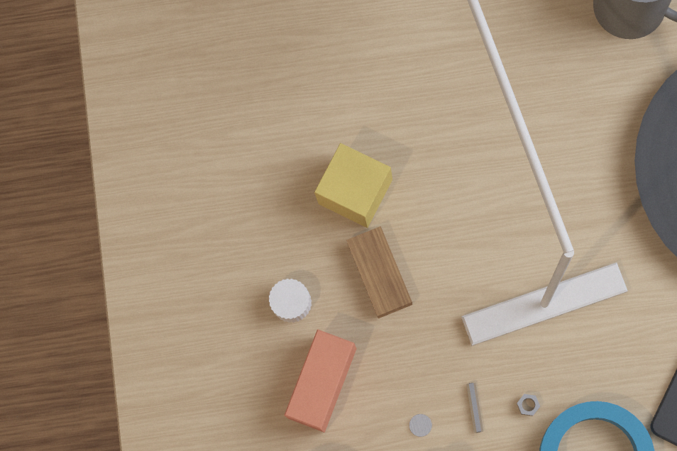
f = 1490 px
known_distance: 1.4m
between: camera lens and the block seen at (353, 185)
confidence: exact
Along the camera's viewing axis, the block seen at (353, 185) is 1.4m out.
